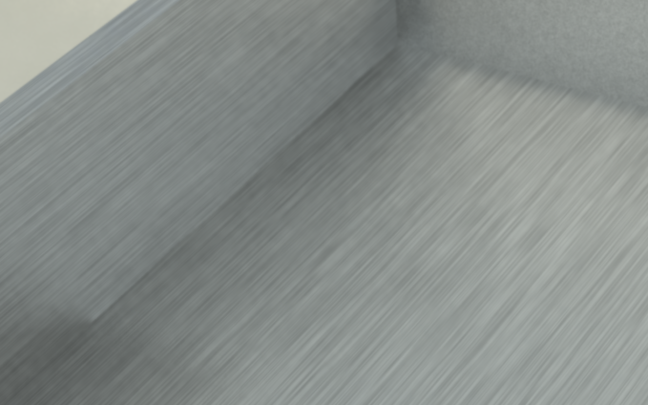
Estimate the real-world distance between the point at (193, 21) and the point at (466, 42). 3.6 in
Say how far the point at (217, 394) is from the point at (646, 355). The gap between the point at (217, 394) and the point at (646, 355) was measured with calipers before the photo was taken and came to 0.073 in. I think there's been a mix-up: it looks like 3.2 in, not 0.073 in.
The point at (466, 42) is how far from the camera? 19.4 in
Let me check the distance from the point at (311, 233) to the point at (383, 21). 2.9 in
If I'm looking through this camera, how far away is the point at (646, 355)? 15.7 in
